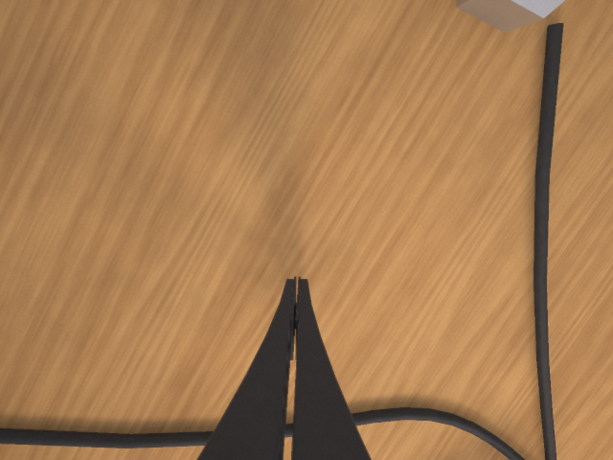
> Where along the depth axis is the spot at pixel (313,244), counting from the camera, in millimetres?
155 mm
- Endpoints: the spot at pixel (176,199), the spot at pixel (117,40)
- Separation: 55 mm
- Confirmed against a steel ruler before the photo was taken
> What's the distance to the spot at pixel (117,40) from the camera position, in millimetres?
127 mm
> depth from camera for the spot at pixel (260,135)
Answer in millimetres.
141 mm
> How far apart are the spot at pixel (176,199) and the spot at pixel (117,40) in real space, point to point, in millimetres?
55 mm
